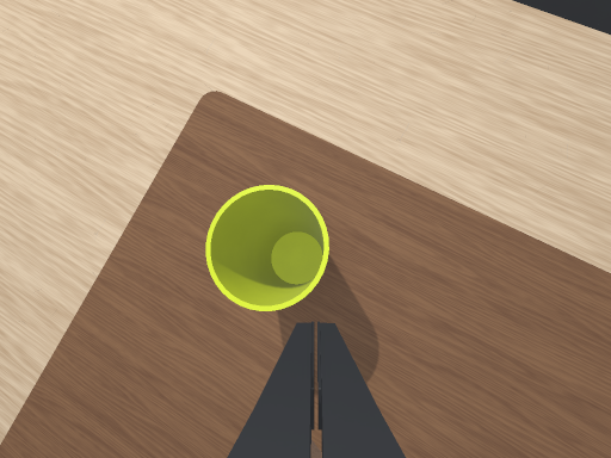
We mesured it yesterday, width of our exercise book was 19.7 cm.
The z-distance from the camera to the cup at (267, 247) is 30 cm.
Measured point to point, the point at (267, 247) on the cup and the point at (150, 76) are 22.4 cm apart.
